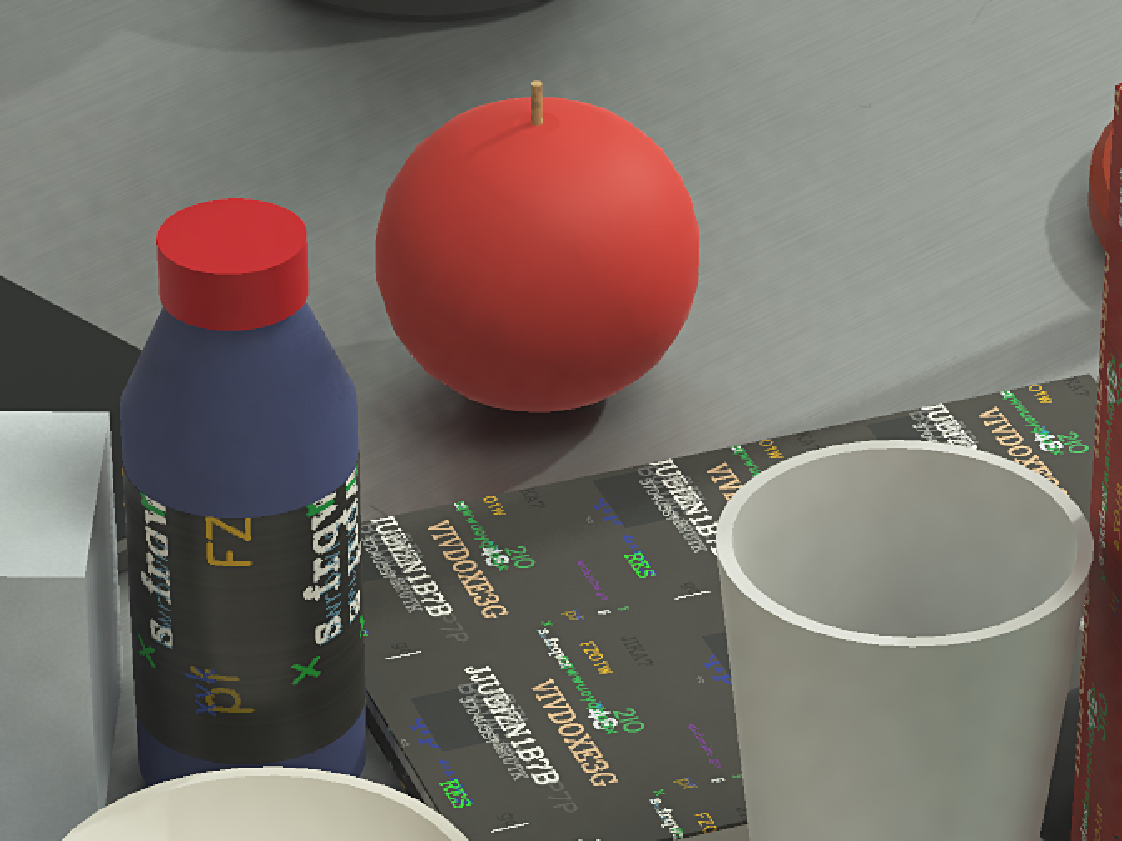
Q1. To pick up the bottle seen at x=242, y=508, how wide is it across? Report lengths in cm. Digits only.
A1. 4.8

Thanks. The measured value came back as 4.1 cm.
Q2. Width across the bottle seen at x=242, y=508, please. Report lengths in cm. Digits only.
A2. 4.1

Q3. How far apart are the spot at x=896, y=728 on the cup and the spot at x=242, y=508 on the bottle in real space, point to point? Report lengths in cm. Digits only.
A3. 12.8

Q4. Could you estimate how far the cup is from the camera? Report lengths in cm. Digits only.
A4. 91.1

